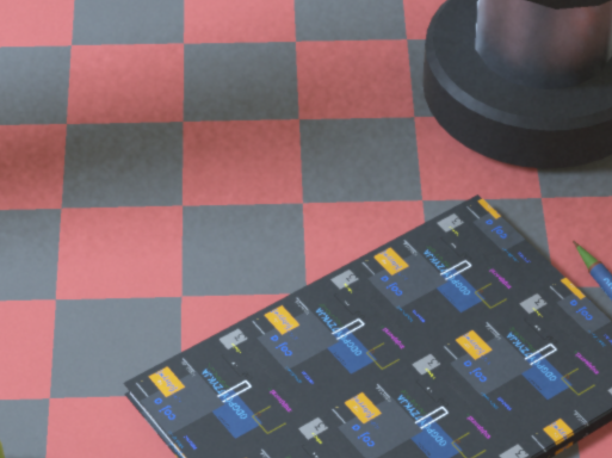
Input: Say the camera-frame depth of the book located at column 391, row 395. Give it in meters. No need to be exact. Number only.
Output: 0.97
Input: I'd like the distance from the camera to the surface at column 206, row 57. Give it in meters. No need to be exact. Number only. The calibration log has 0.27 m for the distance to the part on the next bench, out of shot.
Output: 1.13
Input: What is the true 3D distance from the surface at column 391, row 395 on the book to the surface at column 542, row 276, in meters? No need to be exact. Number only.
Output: 0.1
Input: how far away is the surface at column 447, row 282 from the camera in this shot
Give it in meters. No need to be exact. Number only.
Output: 1.01
